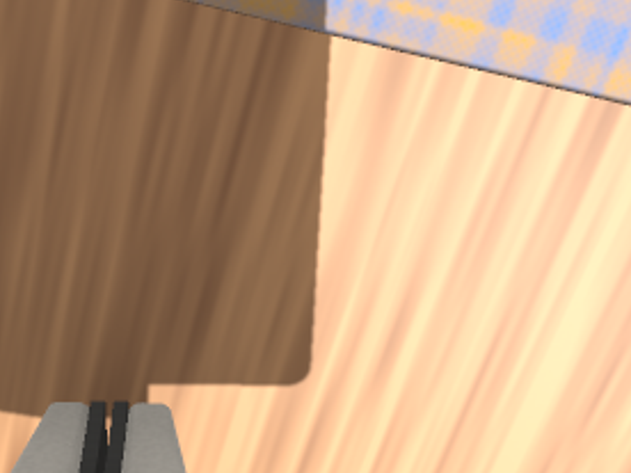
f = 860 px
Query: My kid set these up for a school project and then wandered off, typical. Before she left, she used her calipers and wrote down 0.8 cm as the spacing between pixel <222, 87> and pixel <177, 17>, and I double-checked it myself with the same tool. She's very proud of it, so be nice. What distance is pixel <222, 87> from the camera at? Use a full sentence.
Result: The distance between the lens and pixel <222, 87> is 8.1 cm.
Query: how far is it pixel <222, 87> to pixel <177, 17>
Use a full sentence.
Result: The distance from pixel <222, 87> to pixel <177, 17> is 0.8 cm.
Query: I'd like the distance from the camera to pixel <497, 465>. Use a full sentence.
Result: The camera sees pixel <497, 465> at a depth of 10.5 cm.
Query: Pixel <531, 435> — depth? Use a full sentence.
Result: Pixel <531, 435> sits 10.4 cm from the camera.
